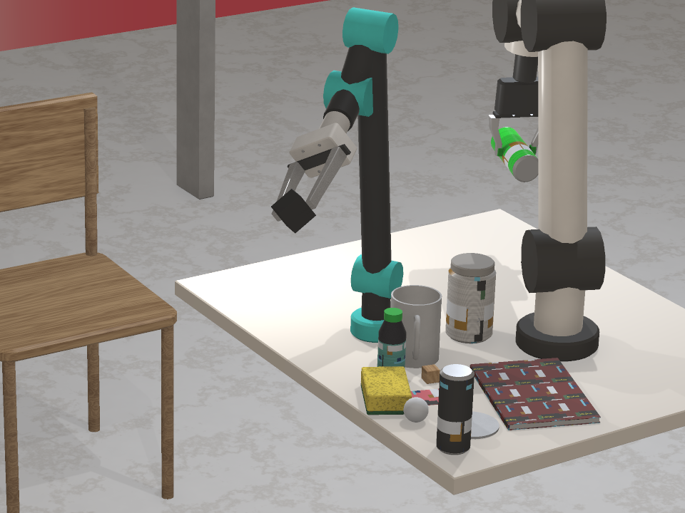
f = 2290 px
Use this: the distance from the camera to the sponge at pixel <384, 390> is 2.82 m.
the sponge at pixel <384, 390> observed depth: 2.82 m
